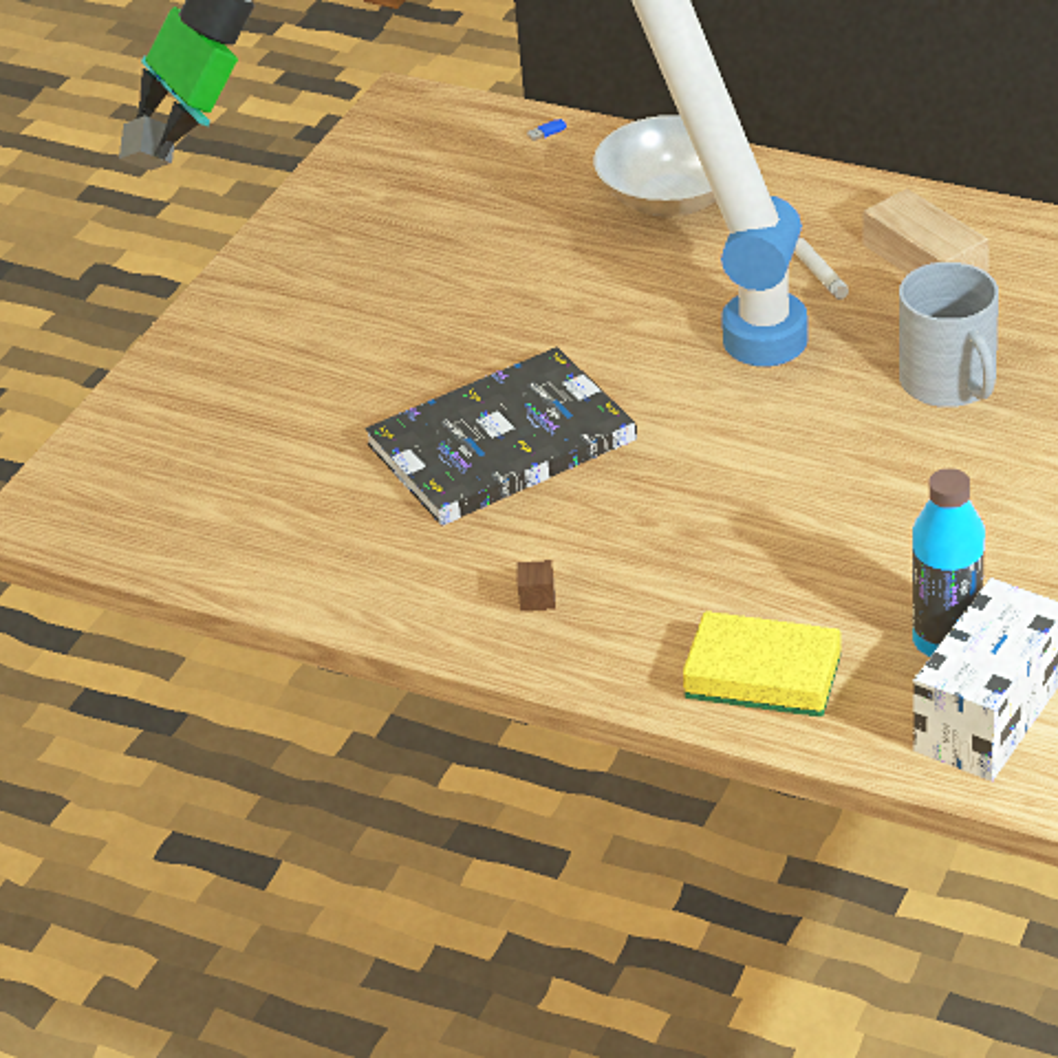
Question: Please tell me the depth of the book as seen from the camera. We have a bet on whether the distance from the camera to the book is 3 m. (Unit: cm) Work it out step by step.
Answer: True span ≈ 19.1 cm
Edges: (399, 478), (600, 389)
Span in pixels = √((600 - 399)² + (478 - 389)²) = 220 px
Focal length ≈ 2740 px
Depth = focal length × true span / span in pixels = 2740 × 19.1 / 220 = 237.9 cm
